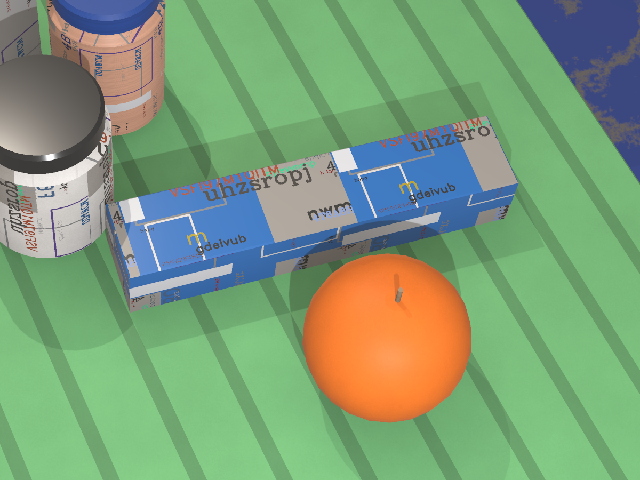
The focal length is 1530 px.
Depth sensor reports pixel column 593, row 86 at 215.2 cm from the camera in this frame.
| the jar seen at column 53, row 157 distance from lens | 84.1 cm |
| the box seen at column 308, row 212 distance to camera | 91.5 cm |
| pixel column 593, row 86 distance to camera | 215.2 cm |
